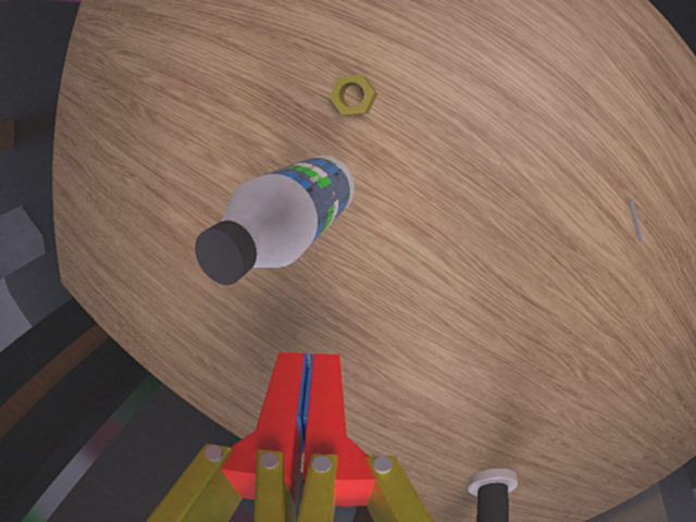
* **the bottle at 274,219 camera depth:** 16.1 cm
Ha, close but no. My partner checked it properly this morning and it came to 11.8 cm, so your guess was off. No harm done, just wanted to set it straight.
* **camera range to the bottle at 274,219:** 11.8 cm
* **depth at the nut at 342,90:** 16.8 cm
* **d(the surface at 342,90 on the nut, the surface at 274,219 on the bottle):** 10.2 cm
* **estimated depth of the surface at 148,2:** 16.7 cm
